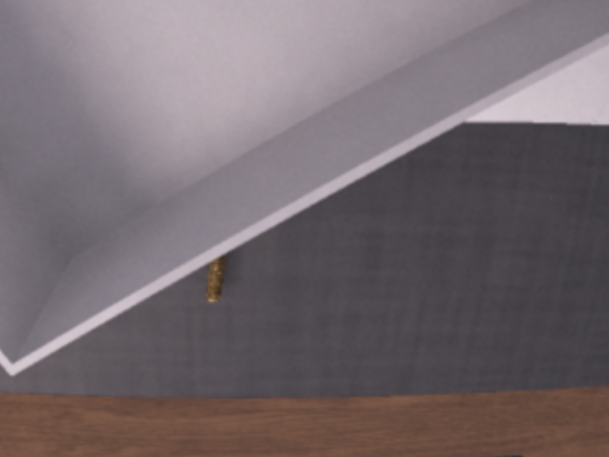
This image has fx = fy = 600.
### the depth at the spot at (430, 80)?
Somewhere near 142 mm.

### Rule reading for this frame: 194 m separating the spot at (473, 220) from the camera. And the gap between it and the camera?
Roughly 194 mm. The 194 m figure must have the wrong number or unit.

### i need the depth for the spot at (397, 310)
The spot at (397, 310) sits about 201 mm away.

